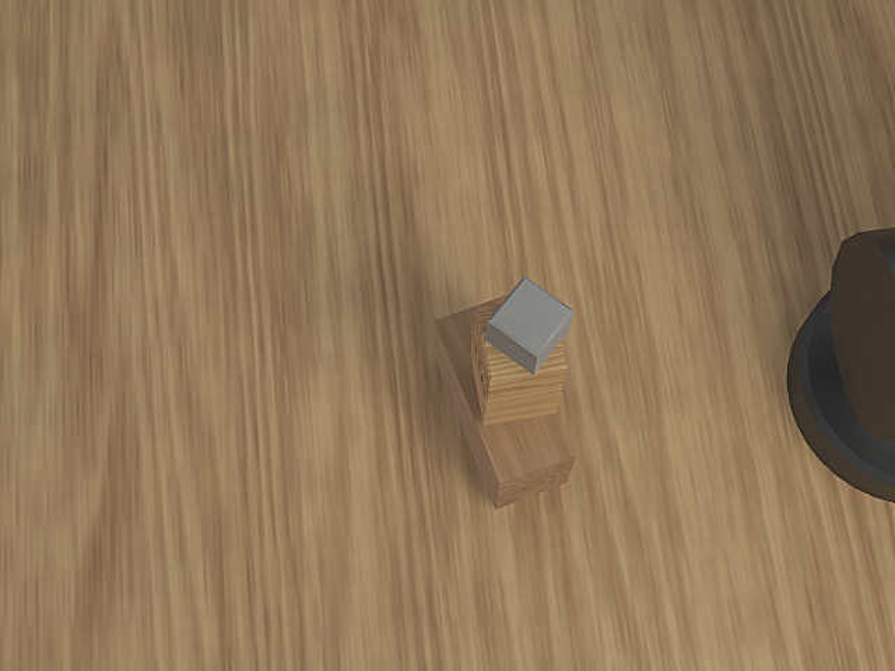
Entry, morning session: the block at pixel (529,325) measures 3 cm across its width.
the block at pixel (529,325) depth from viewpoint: 58 cm
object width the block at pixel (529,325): 3 cm
